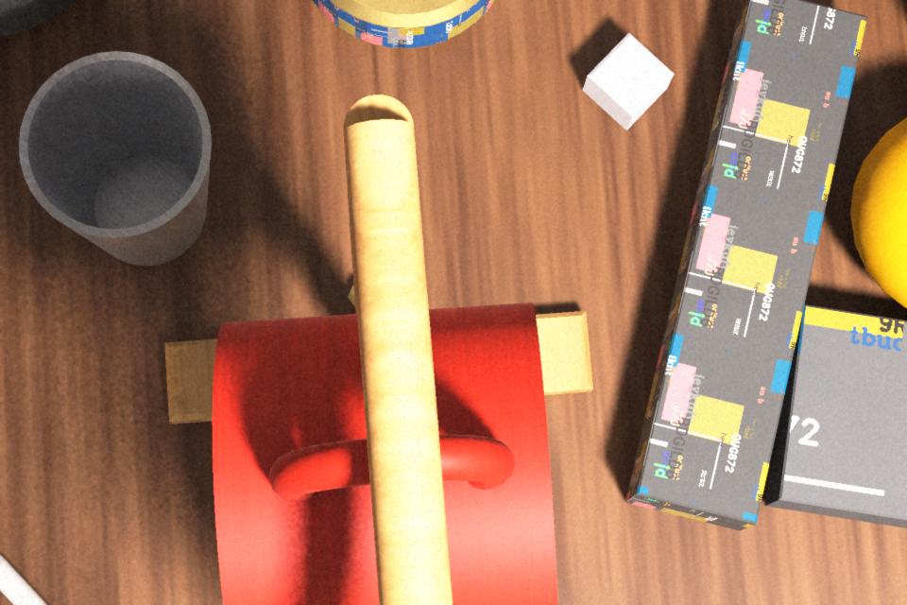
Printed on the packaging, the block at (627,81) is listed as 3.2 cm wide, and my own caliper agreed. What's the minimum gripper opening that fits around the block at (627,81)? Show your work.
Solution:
Real size = 3.2 cm (from the question)
Answer: 3.2 cm
